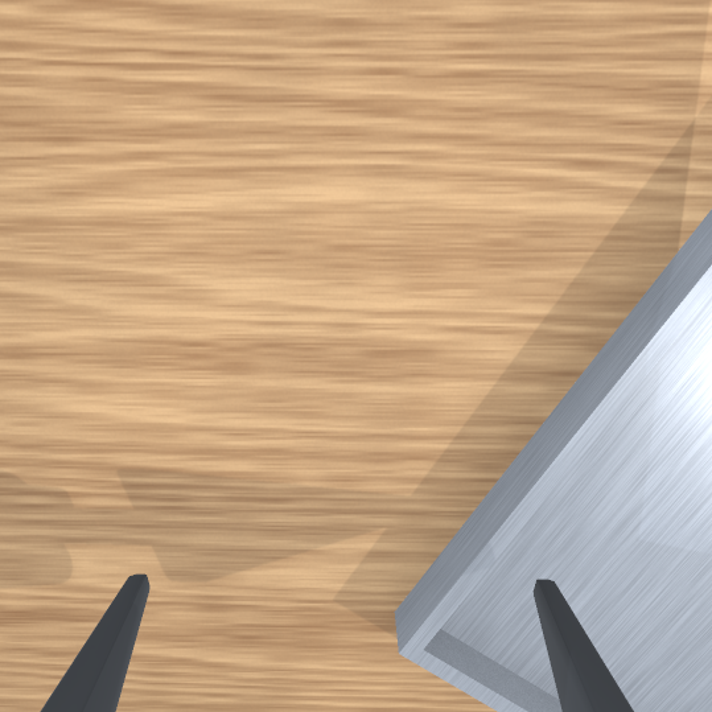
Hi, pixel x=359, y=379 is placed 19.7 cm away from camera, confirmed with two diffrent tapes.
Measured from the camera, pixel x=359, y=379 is 19.7 cm away.
